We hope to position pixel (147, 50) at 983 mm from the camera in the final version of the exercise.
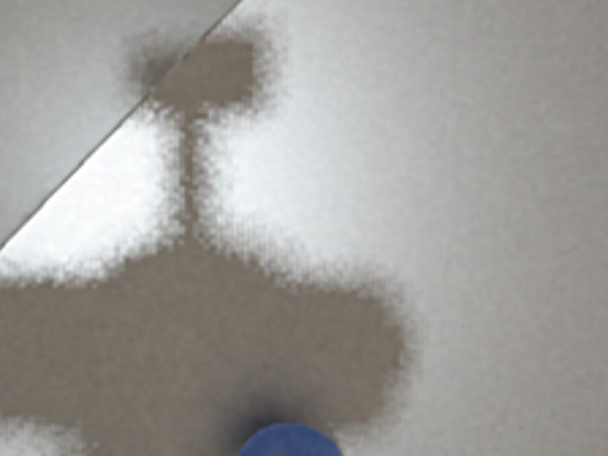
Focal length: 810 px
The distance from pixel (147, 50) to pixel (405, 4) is 649 mm.
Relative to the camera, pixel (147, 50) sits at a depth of 1000 mm.
